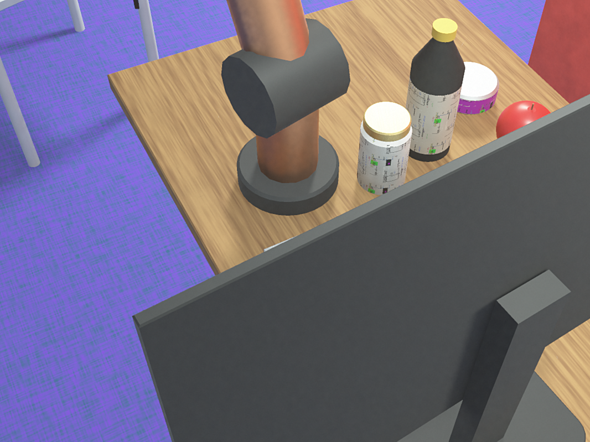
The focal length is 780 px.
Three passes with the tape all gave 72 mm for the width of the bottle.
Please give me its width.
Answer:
72 mm
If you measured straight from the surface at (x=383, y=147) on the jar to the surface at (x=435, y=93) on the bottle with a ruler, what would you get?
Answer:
About 107 mm
